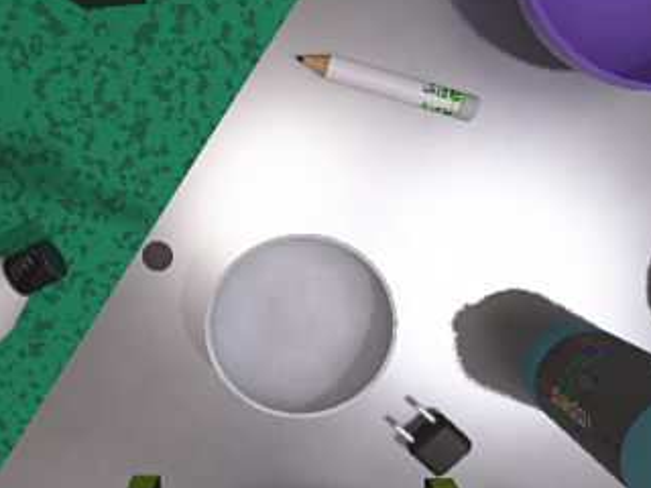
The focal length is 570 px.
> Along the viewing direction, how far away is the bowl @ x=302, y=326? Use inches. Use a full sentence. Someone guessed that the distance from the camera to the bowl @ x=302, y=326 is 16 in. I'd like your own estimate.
Along the camera's viewing axis, the bowl @ x=302, y=326 is 14.2 in out.
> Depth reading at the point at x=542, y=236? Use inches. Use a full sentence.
The camera is separated from the point at x=542, y=236 by 14.7 in.
